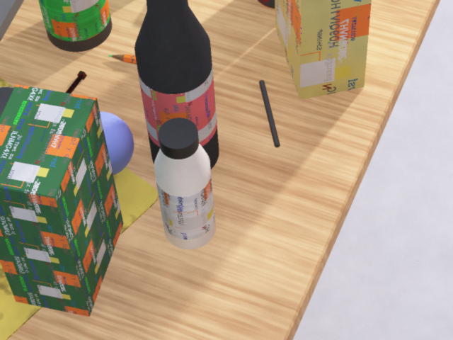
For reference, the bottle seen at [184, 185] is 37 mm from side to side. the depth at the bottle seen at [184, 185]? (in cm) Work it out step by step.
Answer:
Real span = 3.7 cm (given)
Endpoints: (157, 186), (211, 180)
Apparent span = √((211 − 157)² + (186 − 180)²) = 54 px
Focal length ≈ 1110 px
Distance from the camera = focal length × real span ÷ apparent span = 1110 × 3.7 ÷ 54 = 76.1 cm
